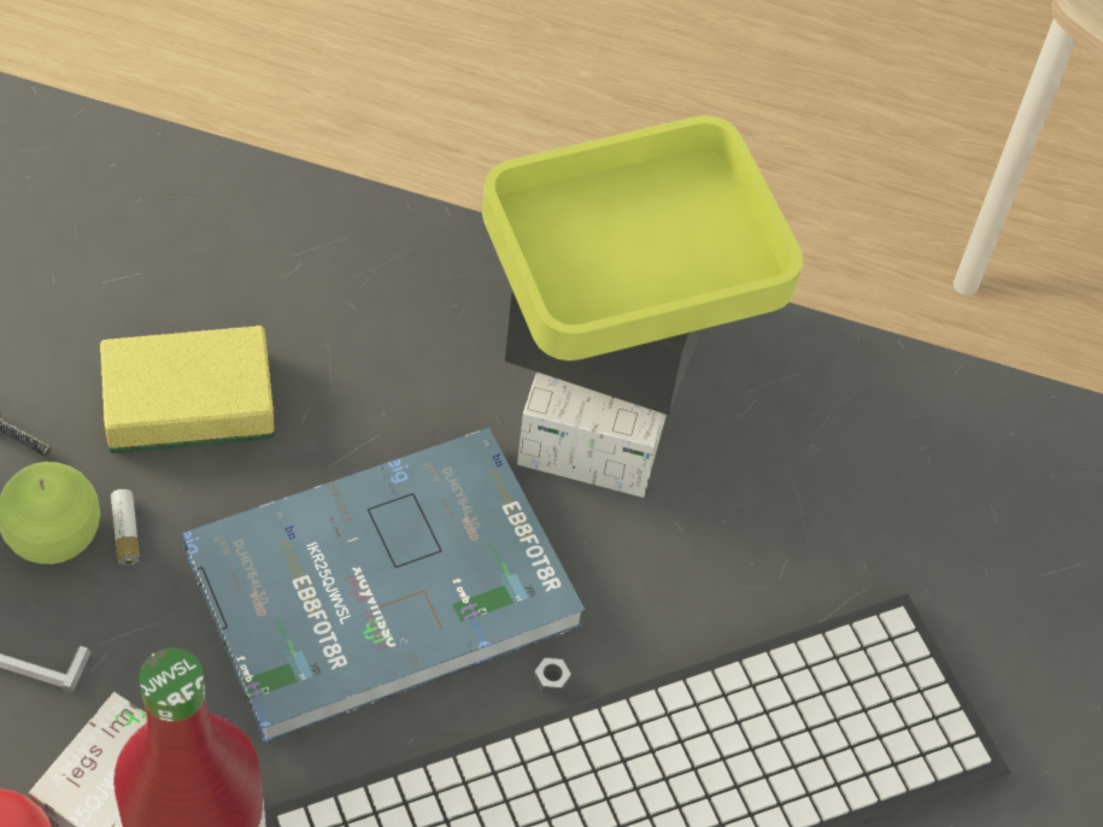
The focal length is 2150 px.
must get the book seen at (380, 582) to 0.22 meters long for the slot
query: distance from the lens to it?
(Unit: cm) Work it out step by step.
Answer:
True span ~ 21.6 cm
Edge pixels: (222, 638), (537, 522)
Apparent span = sqrt((537 - 222)**2 + (638 - 522)**2) = 336 px
Distance = focal length * true span / apparent span = 2150 * 21.6 / 336 = 138.2 cm
